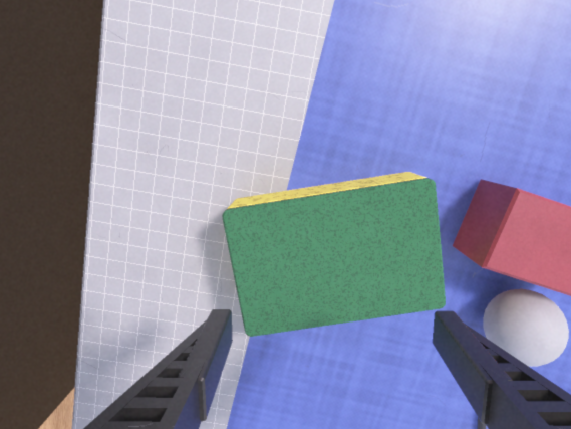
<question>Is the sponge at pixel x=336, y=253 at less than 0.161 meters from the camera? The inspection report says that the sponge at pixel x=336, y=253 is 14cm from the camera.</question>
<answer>Yes</answer>
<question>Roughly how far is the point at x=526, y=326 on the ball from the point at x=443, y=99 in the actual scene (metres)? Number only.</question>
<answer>0.092</answer>
